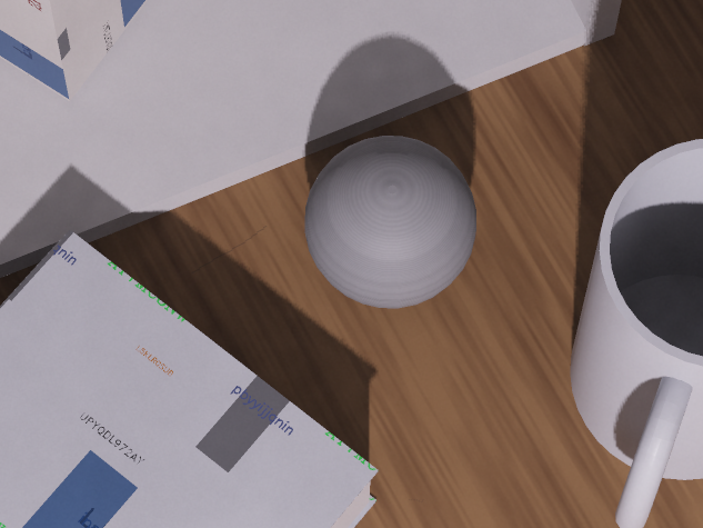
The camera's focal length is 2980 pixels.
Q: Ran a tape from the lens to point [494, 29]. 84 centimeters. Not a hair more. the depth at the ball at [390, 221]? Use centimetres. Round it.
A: Around 78 centimeters
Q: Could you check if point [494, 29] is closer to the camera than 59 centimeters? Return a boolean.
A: False
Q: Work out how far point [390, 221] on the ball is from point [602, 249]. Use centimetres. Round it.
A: Around 7 centimeters
